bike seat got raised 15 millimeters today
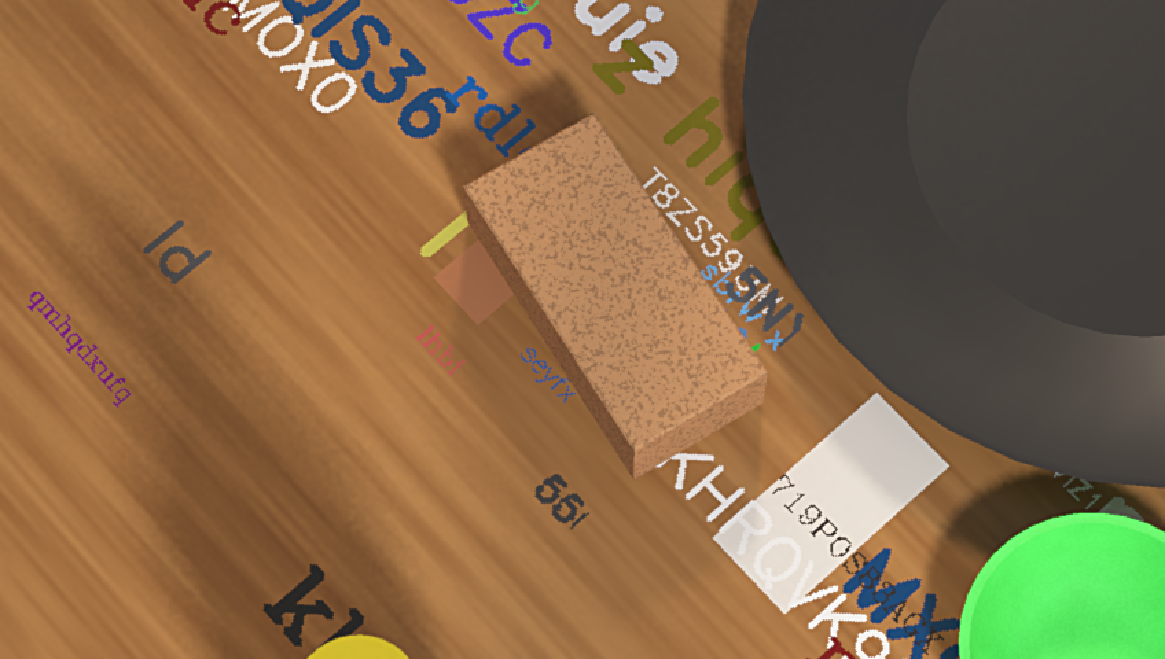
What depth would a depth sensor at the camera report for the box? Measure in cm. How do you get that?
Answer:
Actual span ≈ 10.6 cm
Edges: (524, 153), (707, 436)
Span in the image = √((707 - 524)² + (436 - 153)²) = 337 px
Focal length ≈ 2860 px
Depth = focal length · actual span / span in the image = 2860 · 10.6 / 337 = 90.0 cm
